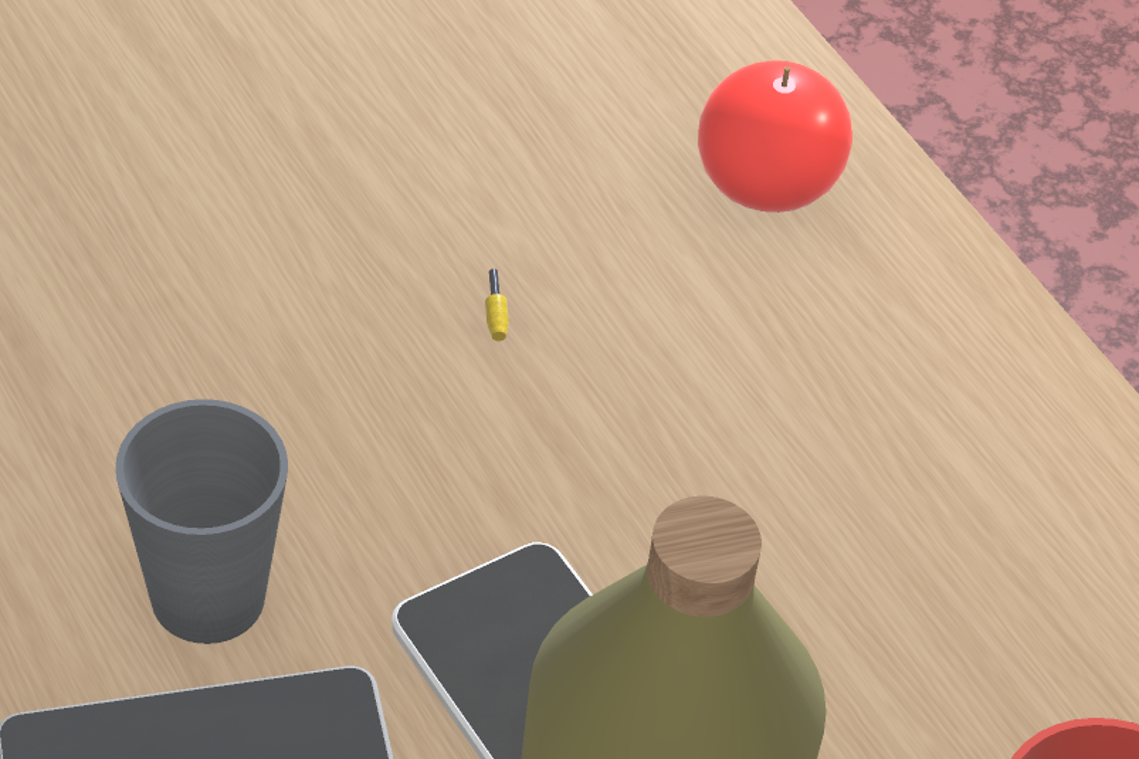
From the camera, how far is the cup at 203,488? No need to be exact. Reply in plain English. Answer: I'd say 113cm.
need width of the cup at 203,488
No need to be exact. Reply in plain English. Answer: It's about 6cm across.
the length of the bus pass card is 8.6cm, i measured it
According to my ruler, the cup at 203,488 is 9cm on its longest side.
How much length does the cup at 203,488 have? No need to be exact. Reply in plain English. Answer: It's 9cm long.
